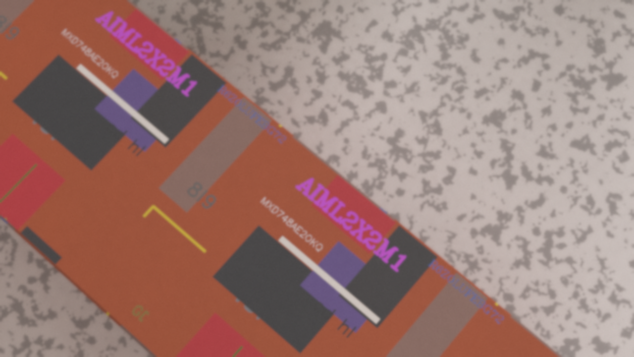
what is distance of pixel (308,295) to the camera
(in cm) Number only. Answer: 28.1
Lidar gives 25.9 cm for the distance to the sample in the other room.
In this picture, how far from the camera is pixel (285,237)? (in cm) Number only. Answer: 28.6
